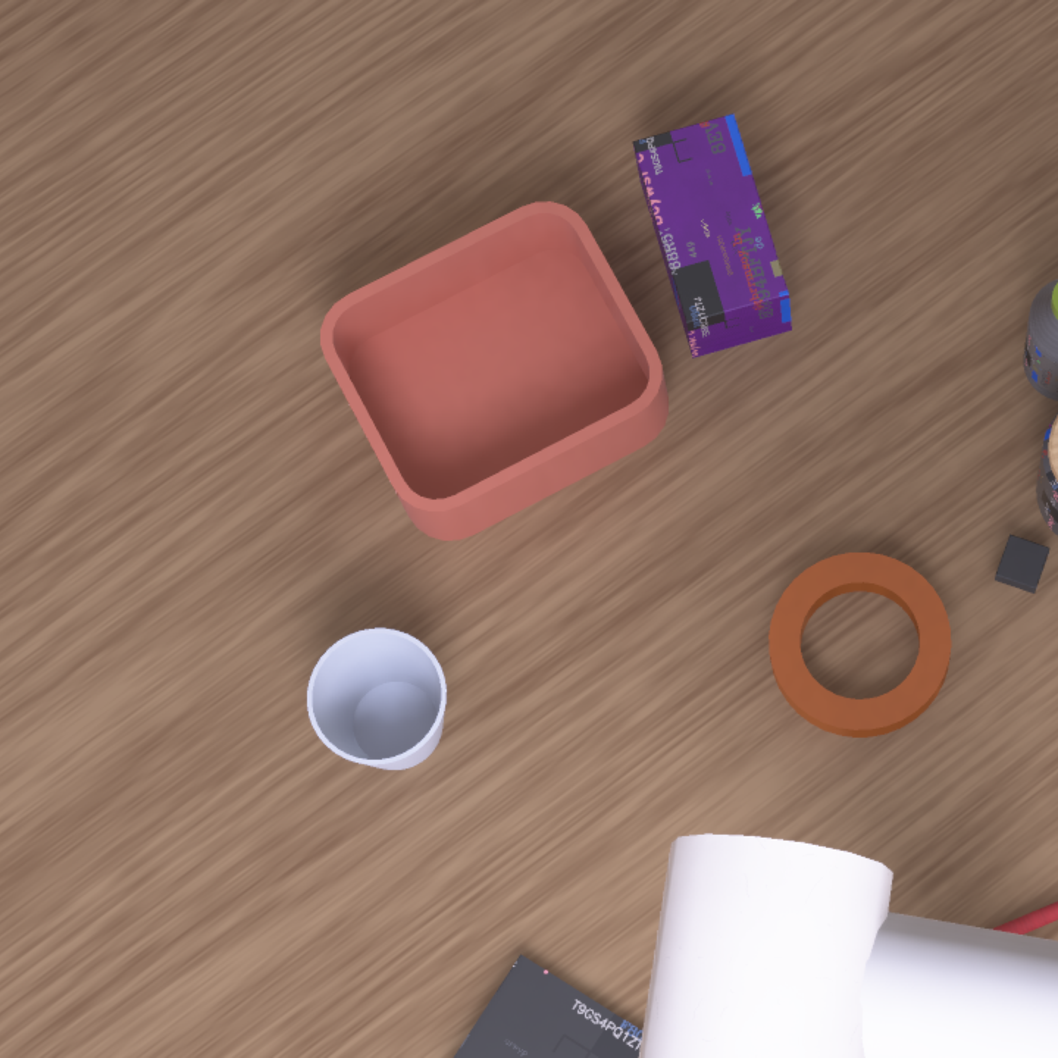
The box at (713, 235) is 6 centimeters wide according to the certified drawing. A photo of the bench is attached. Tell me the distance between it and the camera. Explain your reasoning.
Physical size = 6.0 cm, as given
Opposite edges: (662, 250), (765, 220)
Size in pixels = sqrt((765 - 662)**2 + (250 - 220)**2) = 107 px
Focal length ~ 3300 px
Depth = focal length * physical size / size in pixels = 3300 * 6.0 / 107 = 185.0 cm
